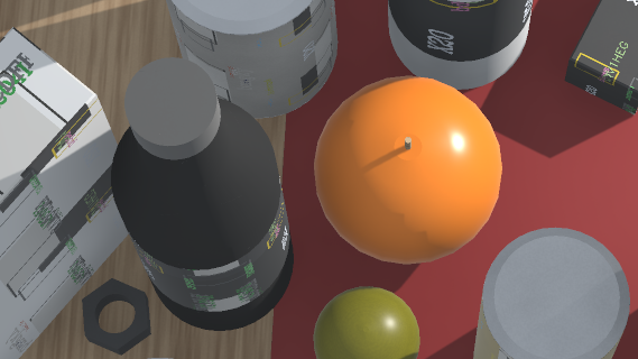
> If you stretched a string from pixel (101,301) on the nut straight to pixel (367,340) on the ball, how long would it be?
11.5 cm
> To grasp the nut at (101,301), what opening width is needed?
2.9 cm
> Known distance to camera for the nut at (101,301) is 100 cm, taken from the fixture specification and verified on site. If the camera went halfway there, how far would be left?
50 cm
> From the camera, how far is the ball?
96.5 cm
